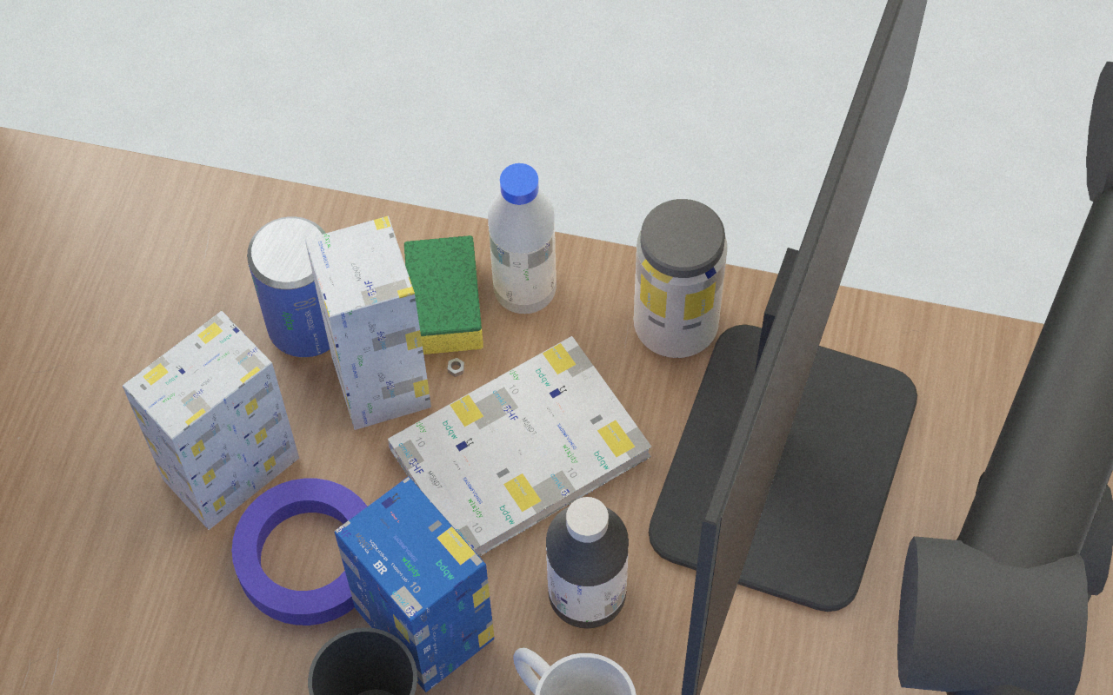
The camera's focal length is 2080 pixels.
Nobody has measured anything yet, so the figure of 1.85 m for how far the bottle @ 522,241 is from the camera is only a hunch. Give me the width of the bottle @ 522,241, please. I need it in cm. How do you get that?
Distance ~ 164.4 cm
Opposite edges: (489, 239), (553, 237)
Span in the image = sqrt((553 - 489)**2 + (239 - 237)**2) = 64 px
Actual span = distance * span in the image / focal length = 164.4 * 64 / 2080 = 5.1 cm
